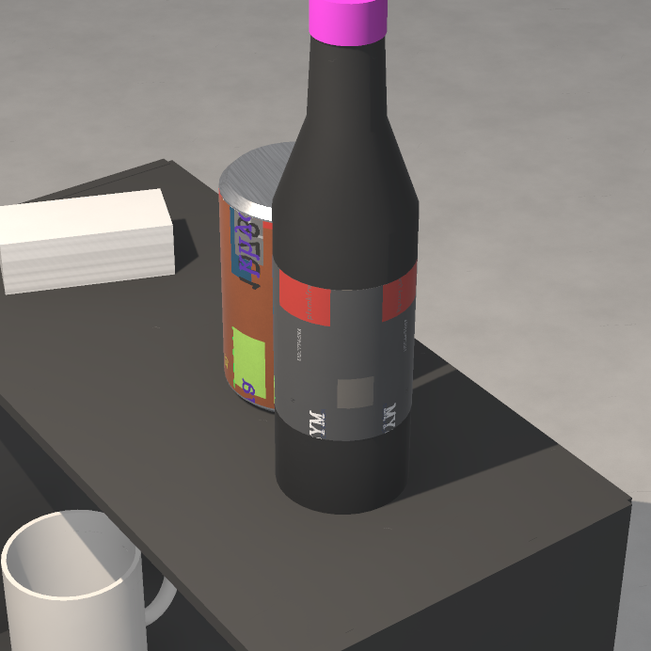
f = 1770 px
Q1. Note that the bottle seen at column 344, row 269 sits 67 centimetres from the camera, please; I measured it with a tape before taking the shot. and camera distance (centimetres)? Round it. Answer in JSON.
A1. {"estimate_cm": 67}

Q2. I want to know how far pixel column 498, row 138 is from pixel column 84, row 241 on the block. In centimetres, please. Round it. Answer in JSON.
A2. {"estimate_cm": 84}

